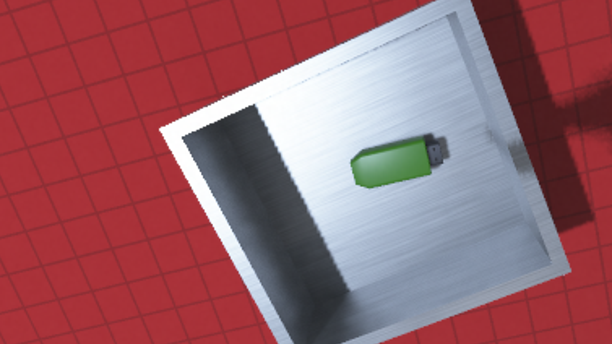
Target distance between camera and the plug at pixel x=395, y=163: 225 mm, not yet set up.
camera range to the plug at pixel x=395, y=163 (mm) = 281
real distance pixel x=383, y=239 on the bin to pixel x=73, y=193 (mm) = 162
